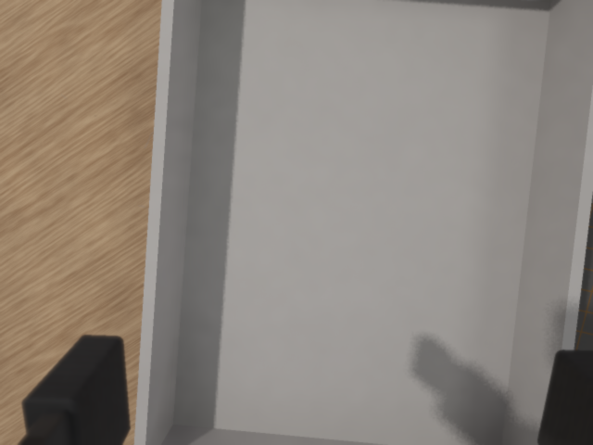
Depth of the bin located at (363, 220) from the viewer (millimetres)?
279 millimeters
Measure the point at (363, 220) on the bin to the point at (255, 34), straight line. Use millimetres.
133 millimeters
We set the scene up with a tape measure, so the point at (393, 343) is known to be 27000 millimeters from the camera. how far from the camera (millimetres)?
I think there's been a mix-up: it looks like 283 millimeters, not 27000 millimeters.
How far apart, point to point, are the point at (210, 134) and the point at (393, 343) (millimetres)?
175 millimeters
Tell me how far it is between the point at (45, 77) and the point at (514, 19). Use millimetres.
294 millimeters
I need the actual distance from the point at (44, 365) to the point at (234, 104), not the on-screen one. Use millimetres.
213 millimeters
